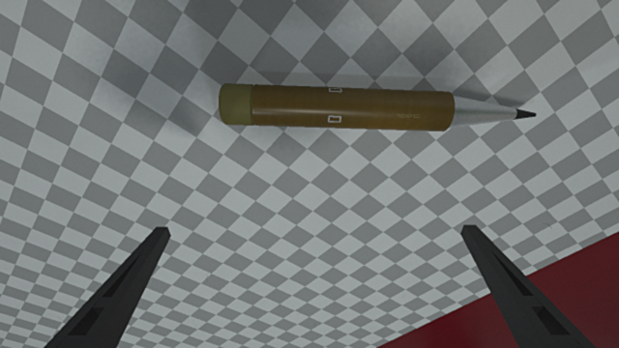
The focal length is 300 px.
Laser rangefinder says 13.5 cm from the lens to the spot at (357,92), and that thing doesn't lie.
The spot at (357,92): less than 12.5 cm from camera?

no

